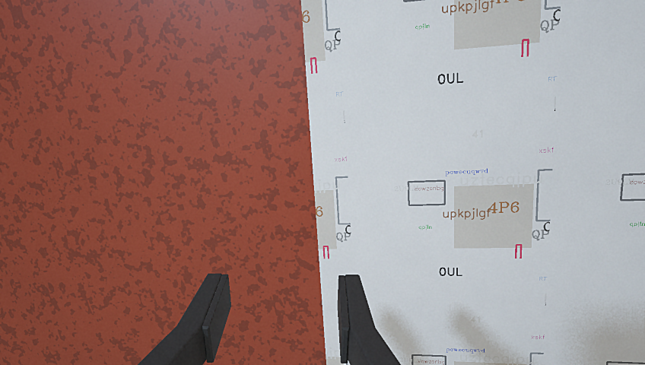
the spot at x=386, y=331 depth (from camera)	8 in.
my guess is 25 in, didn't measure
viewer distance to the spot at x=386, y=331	8 in.
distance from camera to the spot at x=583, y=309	7 in.
